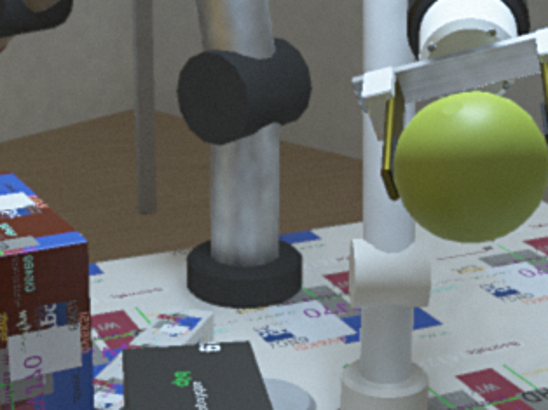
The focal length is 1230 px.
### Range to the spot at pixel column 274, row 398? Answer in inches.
28.8 inches

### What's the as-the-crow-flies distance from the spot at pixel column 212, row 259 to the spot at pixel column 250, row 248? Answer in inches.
1.8 inches

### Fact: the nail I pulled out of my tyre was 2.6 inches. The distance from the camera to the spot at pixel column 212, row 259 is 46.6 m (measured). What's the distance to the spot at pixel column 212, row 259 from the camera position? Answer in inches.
It looks closer to 46.6 inches, so I'd double-check that 46.6 m.

